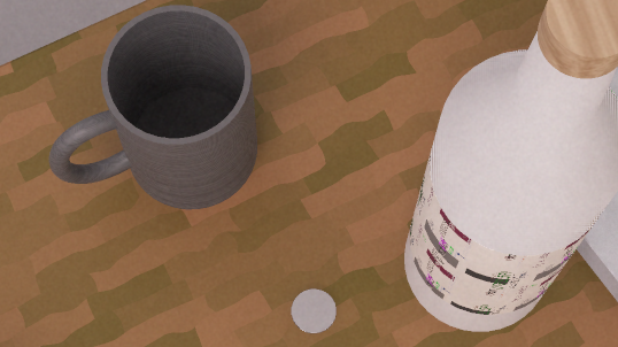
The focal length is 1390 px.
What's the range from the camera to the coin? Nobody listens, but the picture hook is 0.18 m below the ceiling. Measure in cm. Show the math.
True size ≈ 2.3 cm
Endpoints: (298, 295), (330, 327)
Size in pixels = √((330 − 298)² + (327 − 295)²) = 45 px
Depth = focal length × true size / size in pixels = 1390 × 2.3 / 45 = 71.0 cm
